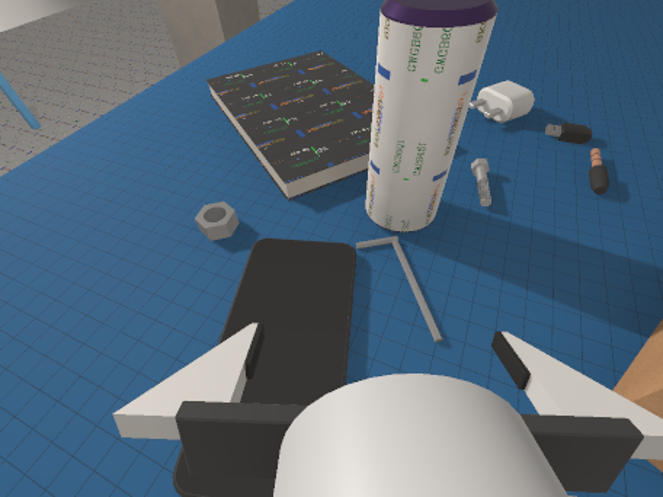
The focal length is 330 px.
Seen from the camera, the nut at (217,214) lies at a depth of 25.1 centimeters.
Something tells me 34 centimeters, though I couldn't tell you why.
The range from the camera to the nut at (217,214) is 25.1 centimeters.
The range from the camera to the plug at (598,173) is 26.4 centimeters.
